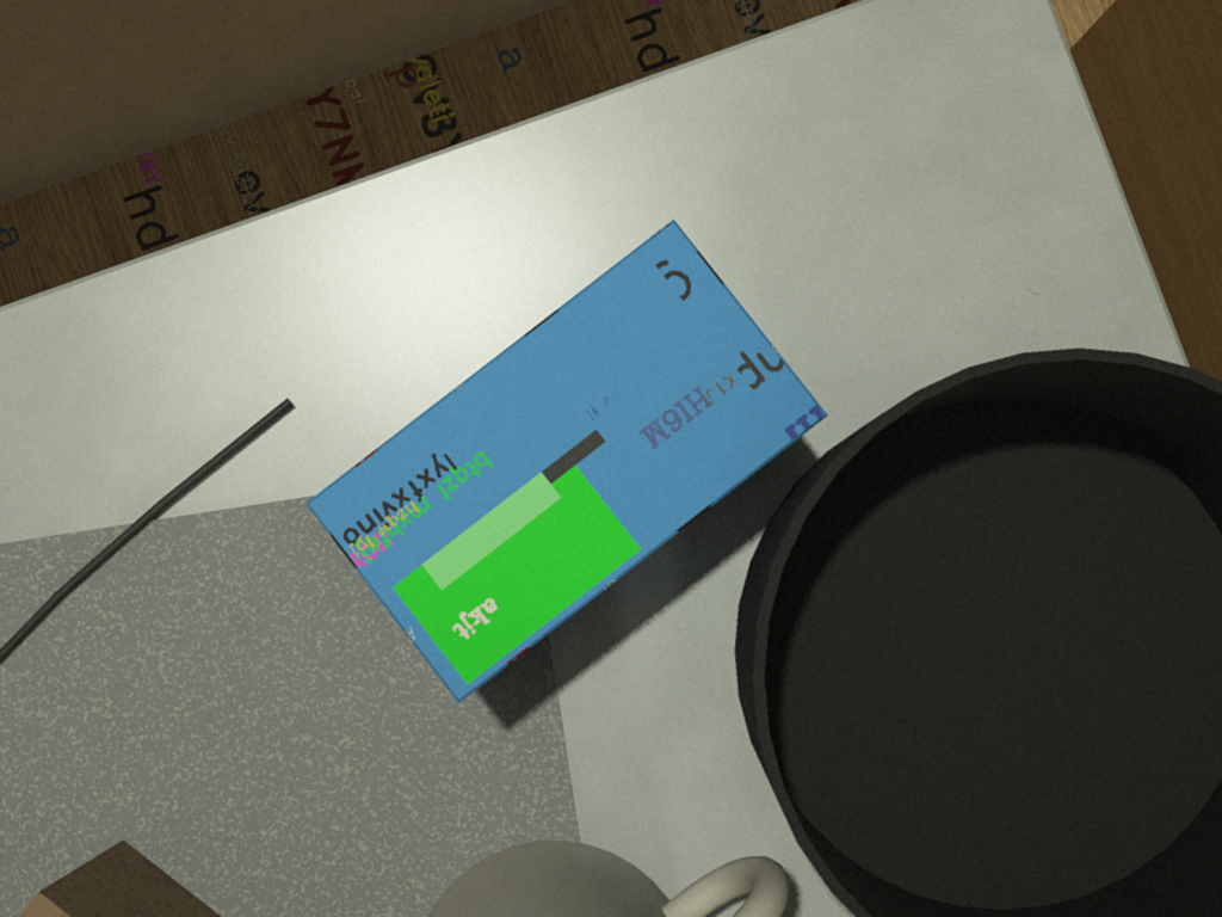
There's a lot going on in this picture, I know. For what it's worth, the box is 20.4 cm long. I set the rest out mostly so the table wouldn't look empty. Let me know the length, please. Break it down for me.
Physical size = 20.4 cm (from the question)
No estimate is needed, so the answer is 20.4 cm.
